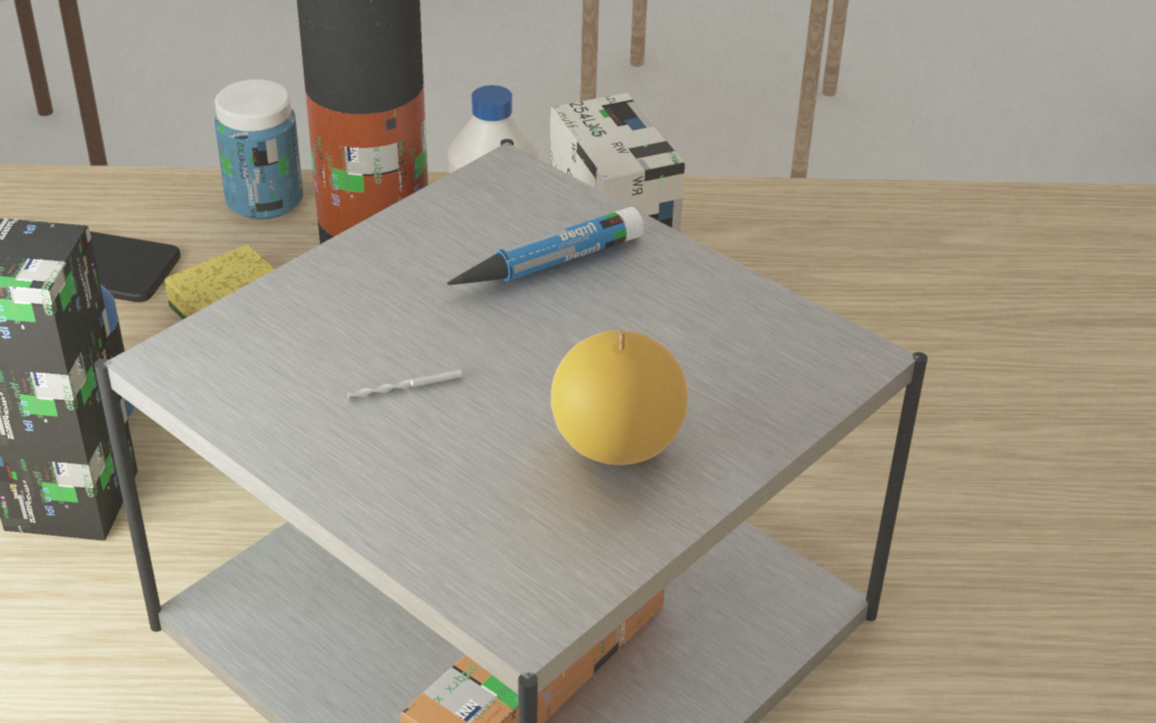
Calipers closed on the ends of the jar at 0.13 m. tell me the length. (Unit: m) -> Based on your figure, 0.13 m.
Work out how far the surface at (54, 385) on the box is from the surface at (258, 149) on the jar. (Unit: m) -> I get 0.436 m.
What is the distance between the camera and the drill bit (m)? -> The camera is 1.035 m from the drill bit.
